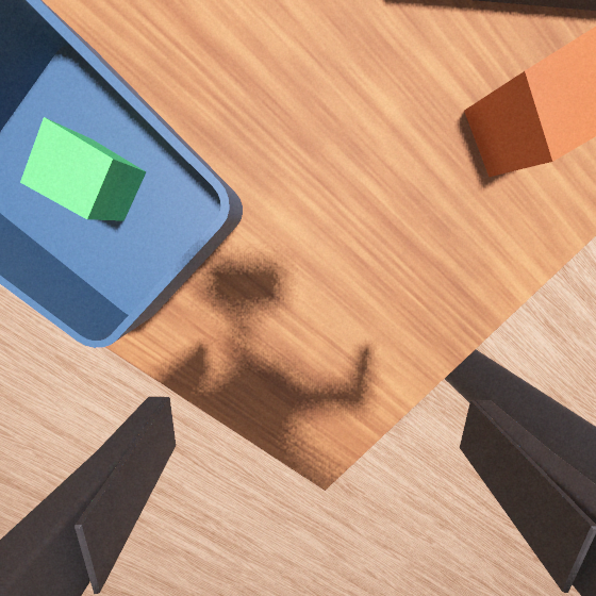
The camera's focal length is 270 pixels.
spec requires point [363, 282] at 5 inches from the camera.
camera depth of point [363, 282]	7 inches
